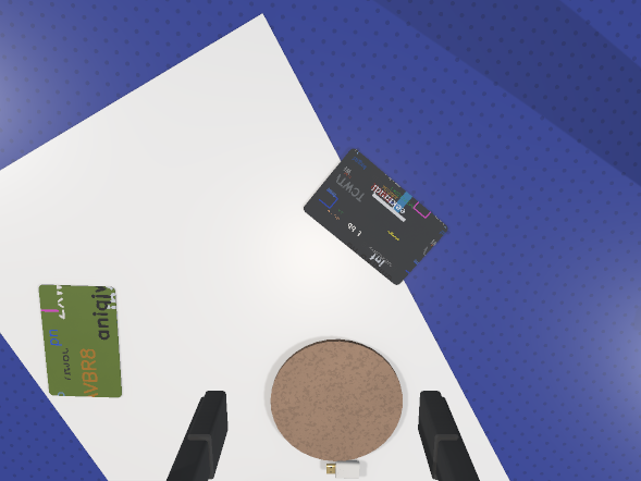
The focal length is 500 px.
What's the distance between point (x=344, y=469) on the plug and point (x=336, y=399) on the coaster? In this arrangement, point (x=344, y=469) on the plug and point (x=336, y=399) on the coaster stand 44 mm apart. 44 mm
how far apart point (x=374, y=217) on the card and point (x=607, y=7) 148 mm
